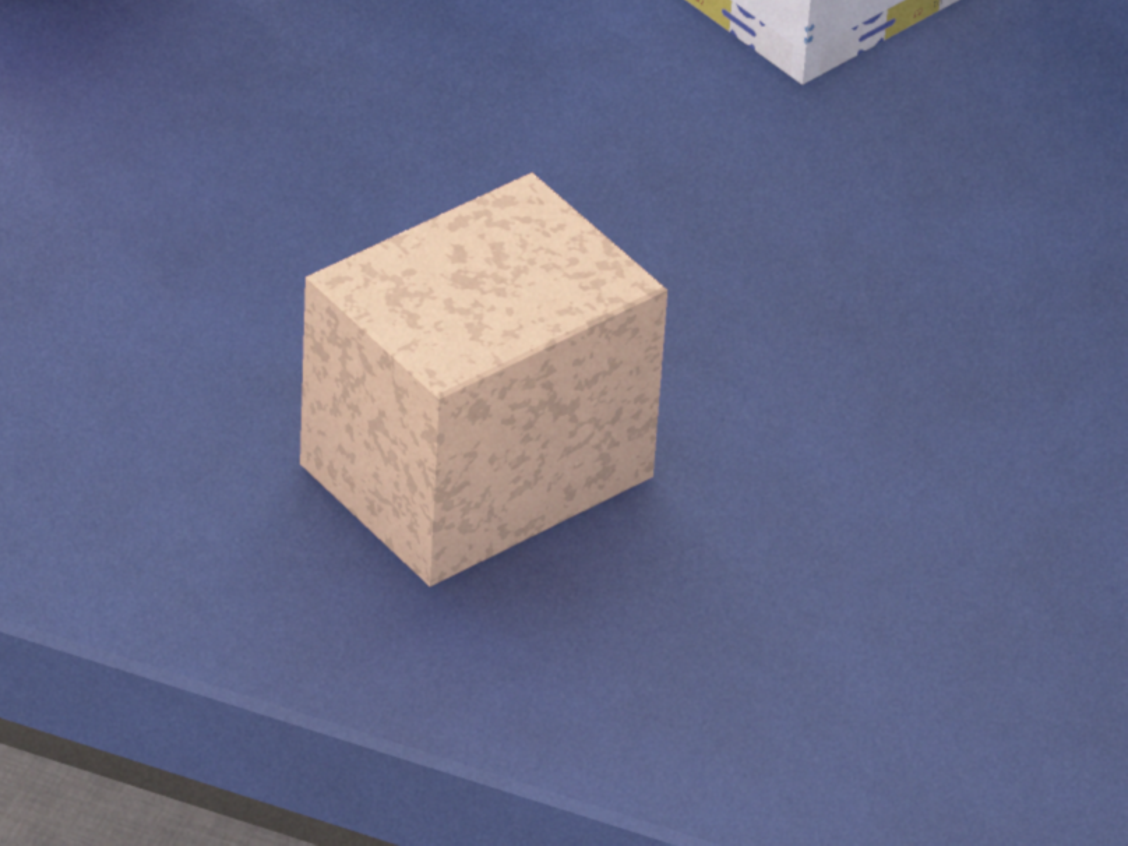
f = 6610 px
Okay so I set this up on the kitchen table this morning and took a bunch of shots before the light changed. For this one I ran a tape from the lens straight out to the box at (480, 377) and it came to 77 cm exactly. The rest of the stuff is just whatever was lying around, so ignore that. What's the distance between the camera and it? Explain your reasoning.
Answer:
Depth = 77.0 cm (your figure)
There's nothing to calculate: the depth is 77.0 cm.
